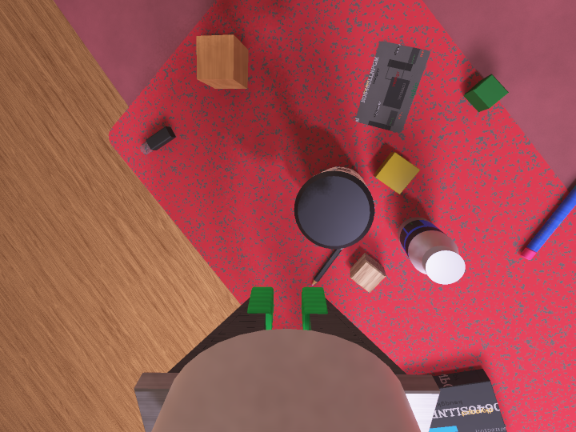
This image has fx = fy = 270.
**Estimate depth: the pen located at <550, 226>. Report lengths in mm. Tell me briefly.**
Somewhere near 289 millimetres.

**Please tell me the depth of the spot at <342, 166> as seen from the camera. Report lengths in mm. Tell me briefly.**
The depth is 333 millimetres.

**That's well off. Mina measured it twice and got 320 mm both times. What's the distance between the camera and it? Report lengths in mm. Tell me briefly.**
It's 320 millimetres away.

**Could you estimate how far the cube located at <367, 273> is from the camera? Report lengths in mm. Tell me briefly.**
The camera is 310 millimetres from the cube located at <367, 273>.

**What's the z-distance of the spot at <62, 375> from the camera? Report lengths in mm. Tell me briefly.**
Depth: 1551 millimetres.

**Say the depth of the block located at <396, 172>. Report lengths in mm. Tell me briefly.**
The depth is 280 millimetres.

